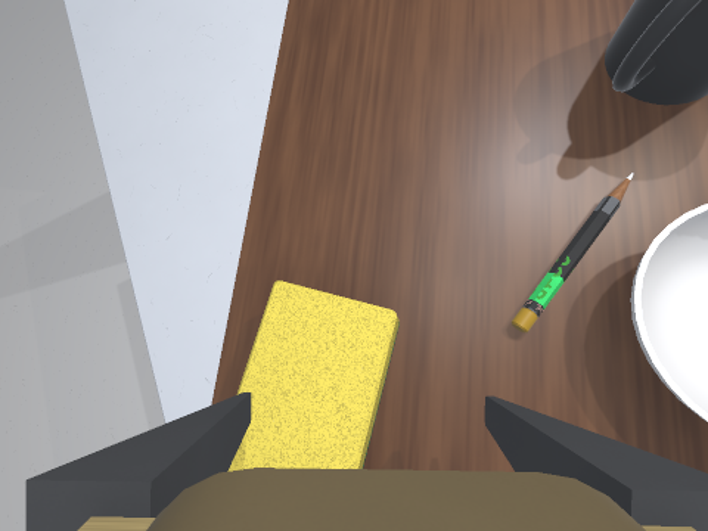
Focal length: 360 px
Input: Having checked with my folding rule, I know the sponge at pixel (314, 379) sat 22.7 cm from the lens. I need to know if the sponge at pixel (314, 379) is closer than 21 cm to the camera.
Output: Nope
